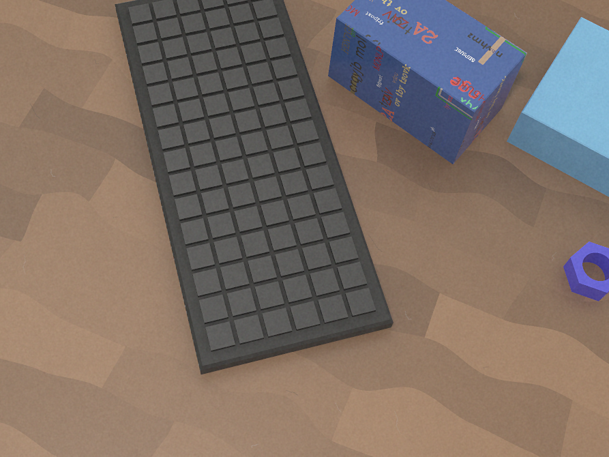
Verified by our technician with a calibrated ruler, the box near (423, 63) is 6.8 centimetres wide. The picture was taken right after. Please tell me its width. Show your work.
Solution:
Physical size = 6.8 cm (from the question)
Answer: 6.8 cm
